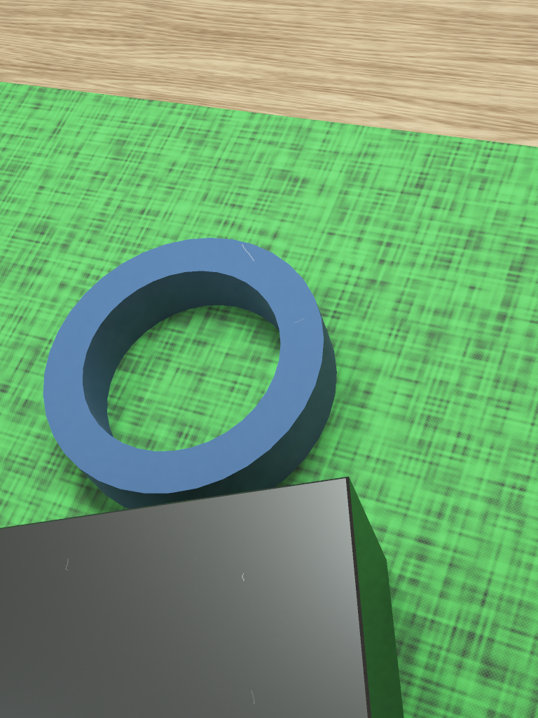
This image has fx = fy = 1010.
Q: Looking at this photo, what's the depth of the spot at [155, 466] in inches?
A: 13.6 inches
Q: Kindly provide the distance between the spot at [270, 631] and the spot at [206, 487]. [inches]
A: 3.4 inches
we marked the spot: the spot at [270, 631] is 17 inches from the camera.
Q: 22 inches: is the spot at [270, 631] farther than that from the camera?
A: No
